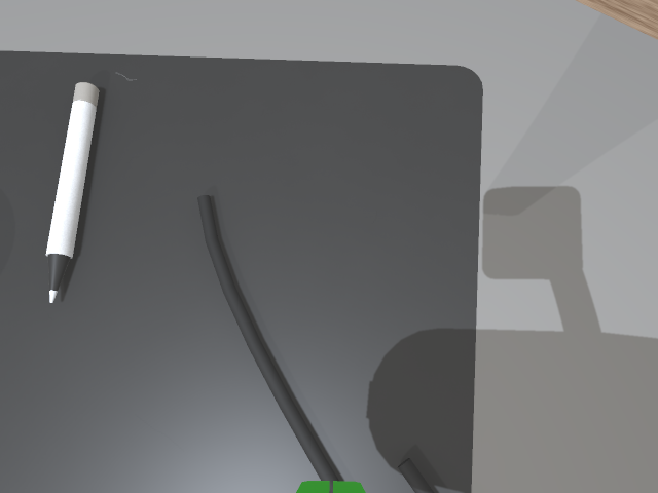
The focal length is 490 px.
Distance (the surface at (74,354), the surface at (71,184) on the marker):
3.5 inches
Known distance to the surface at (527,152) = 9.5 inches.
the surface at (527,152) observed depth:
9.5 inches
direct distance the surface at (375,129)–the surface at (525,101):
3 inches
